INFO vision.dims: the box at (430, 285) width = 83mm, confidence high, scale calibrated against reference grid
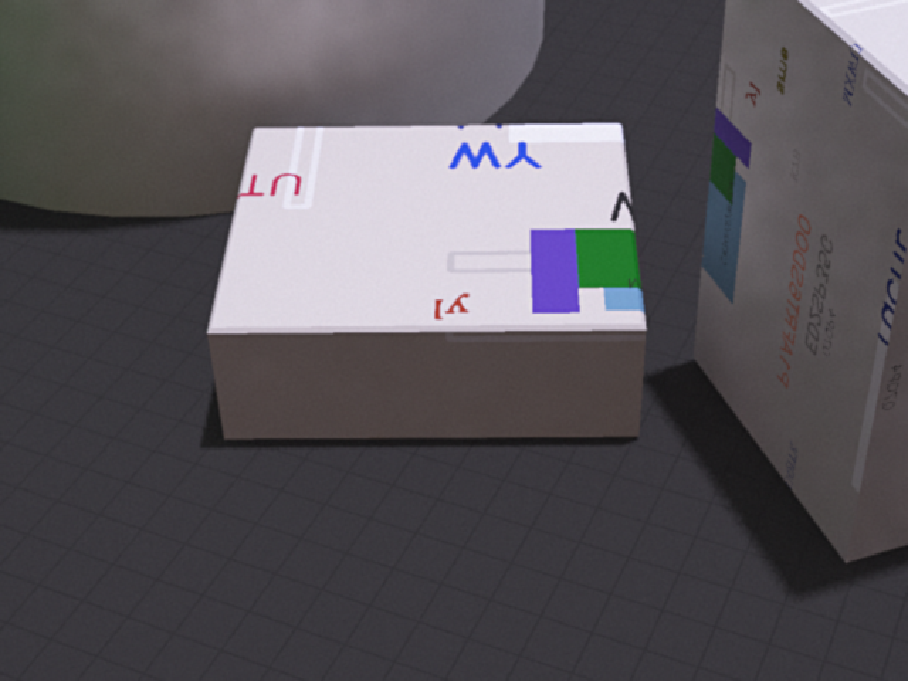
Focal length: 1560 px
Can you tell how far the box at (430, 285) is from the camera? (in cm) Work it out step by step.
True span = 8.3 cm, as given
Edges: (218, 283), (638, 280)
Span in the image = √((638 − 218)² + (283 − 280)²) = 420 px
Depth = focal length × true span / span in the image = 1560 × 8.3 / 420 = 30.8 cm
